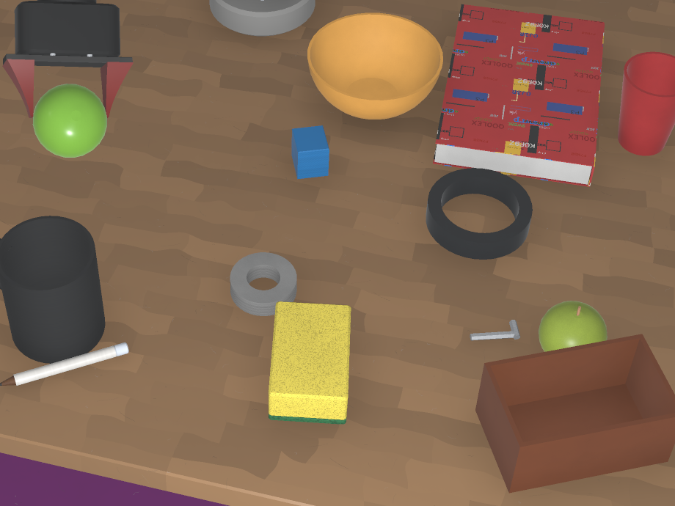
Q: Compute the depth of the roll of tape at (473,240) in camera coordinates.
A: approx. 4.2 feet
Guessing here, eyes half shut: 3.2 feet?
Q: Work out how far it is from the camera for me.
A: approx. 4.2 feet
